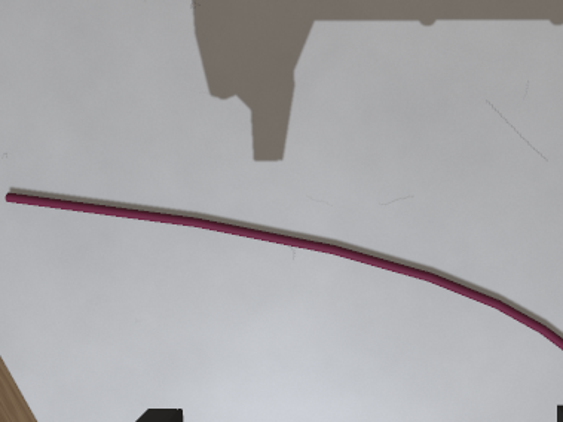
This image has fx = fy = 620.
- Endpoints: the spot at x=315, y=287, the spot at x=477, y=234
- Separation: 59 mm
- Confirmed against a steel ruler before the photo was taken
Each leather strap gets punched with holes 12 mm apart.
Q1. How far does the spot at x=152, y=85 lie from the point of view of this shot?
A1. 213 mm

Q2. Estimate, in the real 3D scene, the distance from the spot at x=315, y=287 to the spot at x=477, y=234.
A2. 59 mm

